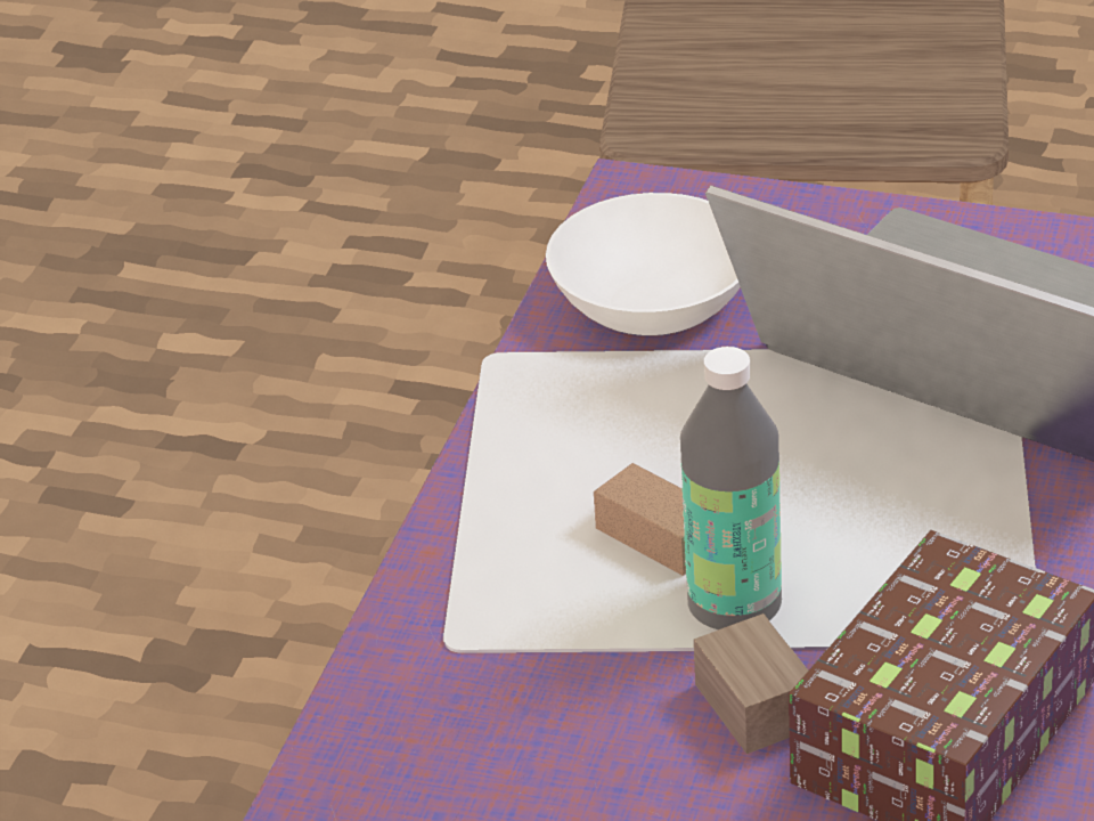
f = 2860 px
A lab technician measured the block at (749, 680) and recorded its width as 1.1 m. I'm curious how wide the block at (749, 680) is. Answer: 1.1 m can't be right. It looks like about 0.07 m.
